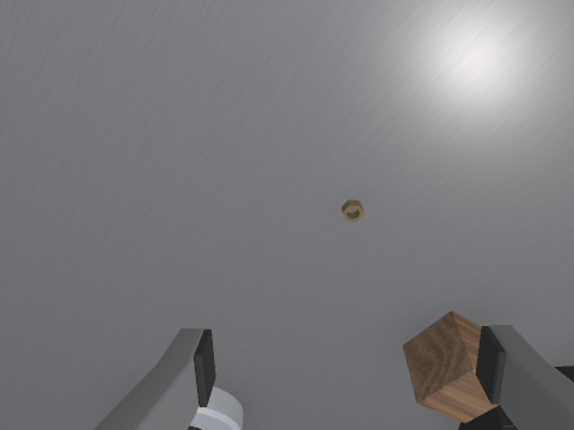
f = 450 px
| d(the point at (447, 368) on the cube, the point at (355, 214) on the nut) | 11 cm |
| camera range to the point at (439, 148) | 20 cm |
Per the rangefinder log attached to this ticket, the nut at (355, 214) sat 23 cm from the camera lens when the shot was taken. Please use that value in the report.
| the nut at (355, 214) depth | 23 cm |
